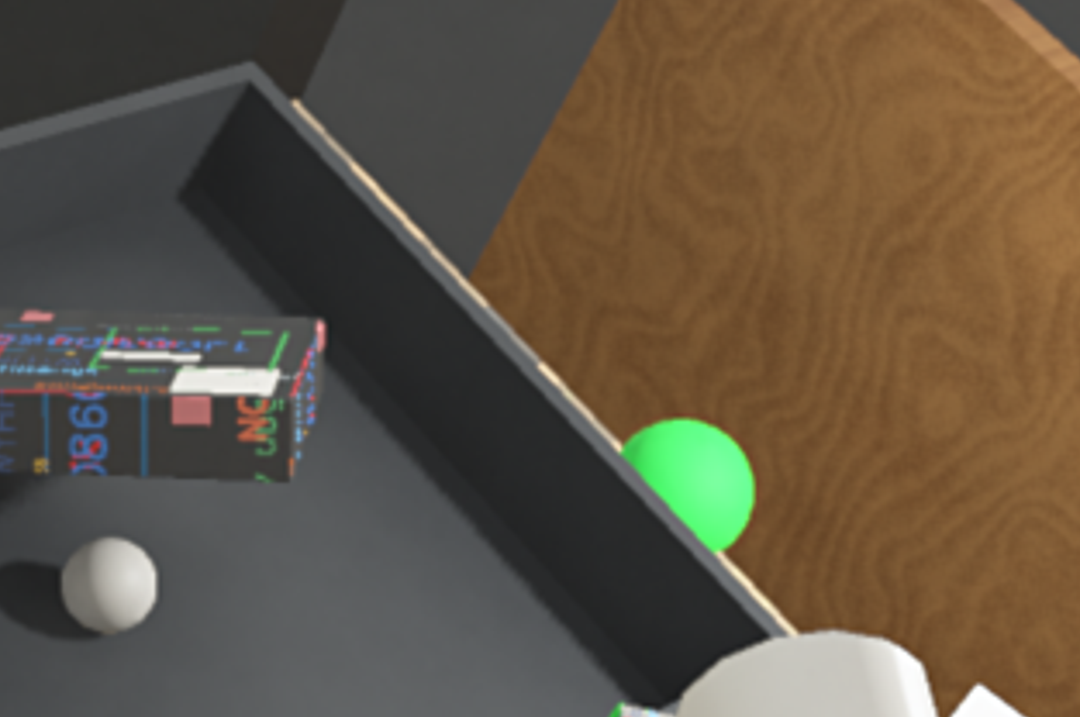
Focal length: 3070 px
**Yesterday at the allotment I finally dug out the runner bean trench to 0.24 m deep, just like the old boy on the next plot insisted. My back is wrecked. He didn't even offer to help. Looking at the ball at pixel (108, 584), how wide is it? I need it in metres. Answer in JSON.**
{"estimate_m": 0.04}

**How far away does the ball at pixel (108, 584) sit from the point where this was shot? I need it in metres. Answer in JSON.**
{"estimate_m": 1.28}

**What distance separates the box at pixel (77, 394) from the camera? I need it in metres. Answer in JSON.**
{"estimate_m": 1.21}

